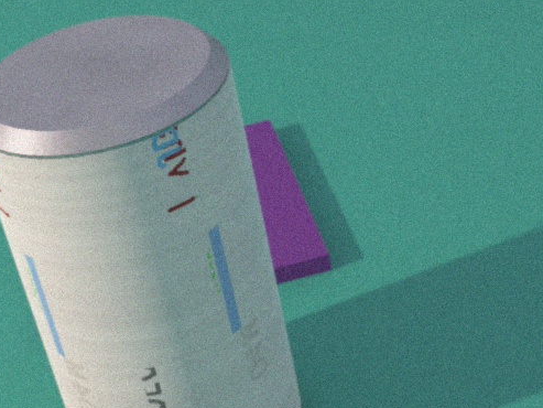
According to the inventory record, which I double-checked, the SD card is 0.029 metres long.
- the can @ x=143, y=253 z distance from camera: 0.316 metres
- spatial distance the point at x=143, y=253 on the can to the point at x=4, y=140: 0.042 metres
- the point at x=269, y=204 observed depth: 0.474 metres
